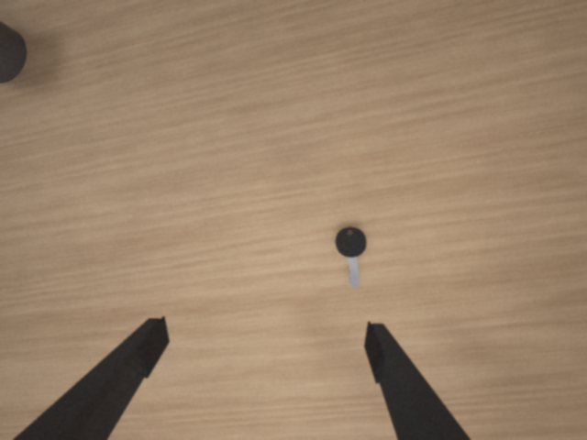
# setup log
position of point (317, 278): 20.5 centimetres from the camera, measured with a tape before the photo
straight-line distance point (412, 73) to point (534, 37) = 9.3 centimetres
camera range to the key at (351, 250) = 19.9 centimetres
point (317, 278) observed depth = 20.5 centimetres
